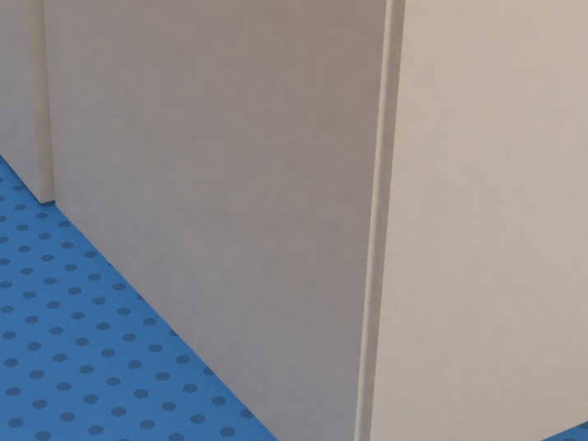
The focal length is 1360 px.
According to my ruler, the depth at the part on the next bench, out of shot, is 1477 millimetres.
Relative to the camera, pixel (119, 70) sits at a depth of 681 millimetres.
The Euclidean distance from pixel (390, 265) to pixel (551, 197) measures 82 millimetres.
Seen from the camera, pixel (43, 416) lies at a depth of 638 millimetres.
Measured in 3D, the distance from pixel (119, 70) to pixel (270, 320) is 161 millimetres.
